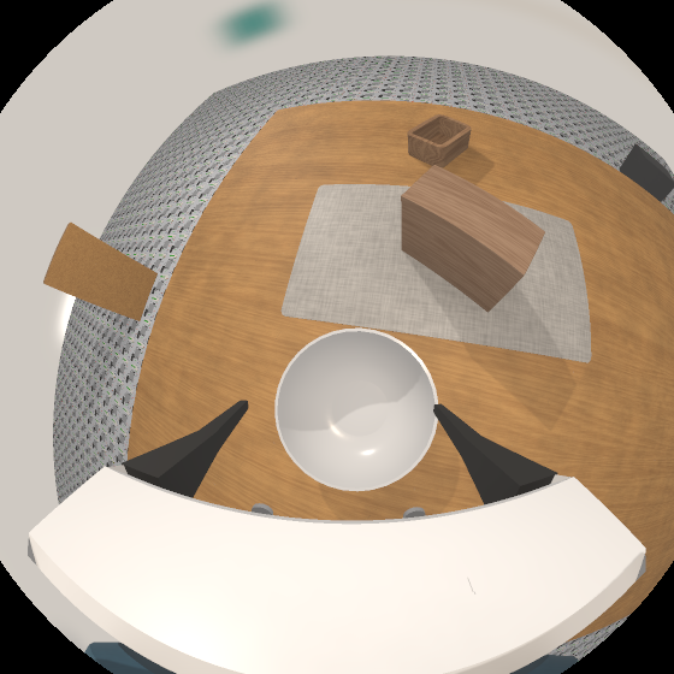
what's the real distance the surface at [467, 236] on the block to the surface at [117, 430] approx 255.2 centimeters
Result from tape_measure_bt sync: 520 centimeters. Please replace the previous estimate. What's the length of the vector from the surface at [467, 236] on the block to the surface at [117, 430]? You said it's 520 centimeters.
